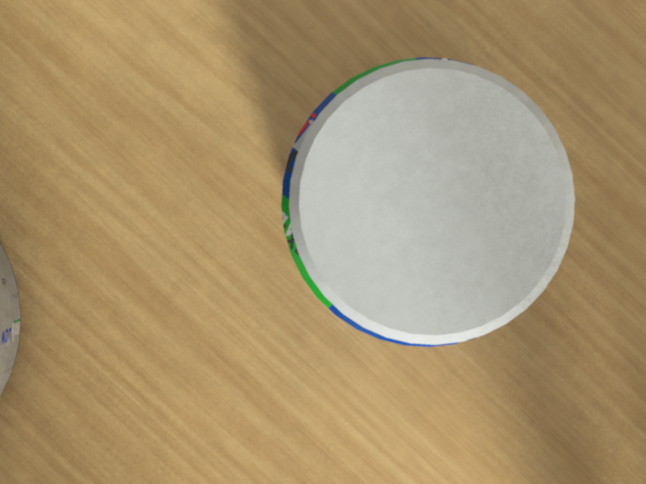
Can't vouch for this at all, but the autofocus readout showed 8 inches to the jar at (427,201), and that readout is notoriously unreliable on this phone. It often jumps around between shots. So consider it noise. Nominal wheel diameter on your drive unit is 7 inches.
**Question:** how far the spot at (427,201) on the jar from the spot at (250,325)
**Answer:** 5 inches

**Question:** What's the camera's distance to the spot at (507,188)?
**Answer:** 10 inches

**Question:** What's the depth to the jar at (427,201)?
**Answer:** 10 inches

